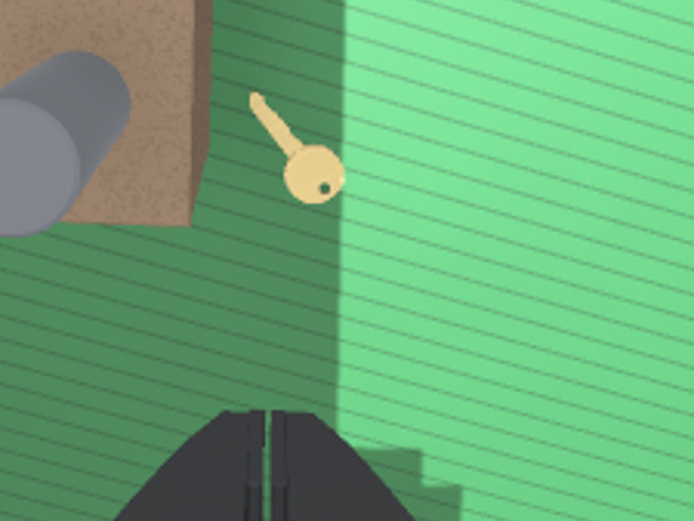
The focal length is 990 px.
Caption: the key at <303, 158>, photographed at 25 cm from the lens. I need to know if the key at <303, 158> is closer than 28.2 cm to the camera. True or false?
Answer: True.
